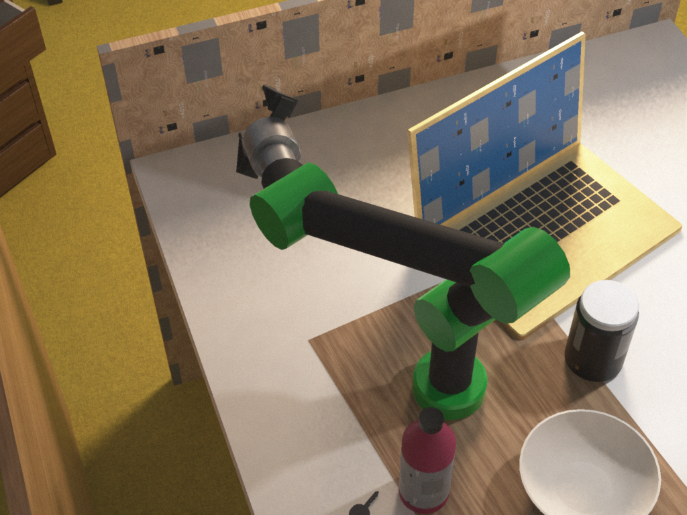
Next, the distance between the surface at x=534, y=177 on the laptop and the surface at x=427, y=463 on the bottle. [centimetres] 63 centimetres
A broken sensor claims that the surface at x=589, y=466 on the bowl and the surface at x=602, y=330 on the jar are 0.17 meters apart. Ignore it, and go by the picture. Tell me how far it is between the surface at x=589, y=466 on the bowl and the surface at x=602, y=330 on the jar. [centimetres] 18 centimetres
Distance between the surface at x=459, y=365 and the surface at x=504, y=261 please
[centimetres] 28 centimetres
